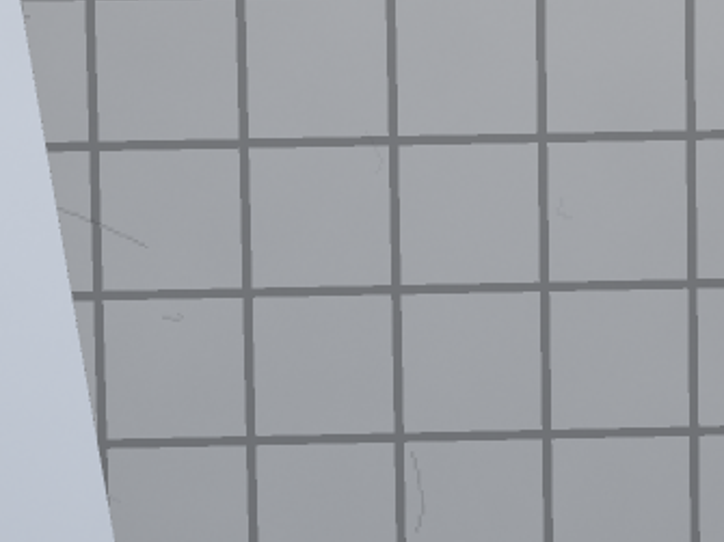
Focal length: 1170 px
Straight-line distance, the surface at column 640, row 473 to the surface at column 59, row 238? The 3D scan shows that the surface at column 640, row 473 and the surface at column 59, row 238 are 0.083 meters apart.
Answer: 0.083 meters
